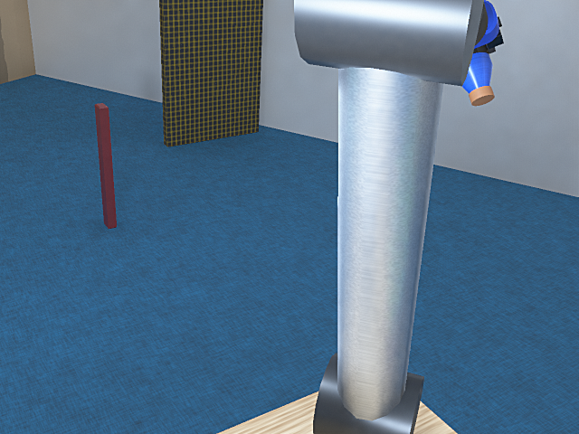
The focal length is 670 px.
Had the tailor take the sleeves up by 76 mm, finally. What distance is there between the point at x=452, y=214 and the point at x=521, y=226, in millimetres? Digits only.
272

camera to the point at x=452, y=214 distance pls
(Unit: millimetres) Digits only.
2755

